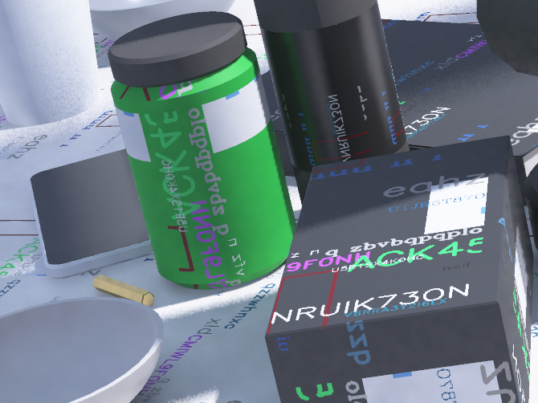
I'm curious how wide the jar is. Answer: 73 mm
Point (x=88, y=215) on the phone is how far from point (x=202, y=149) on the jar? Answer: 162 mm
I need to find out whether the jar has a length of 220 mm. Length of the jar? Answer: 137 mm
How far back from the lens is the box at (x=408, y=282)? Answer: 873 mm
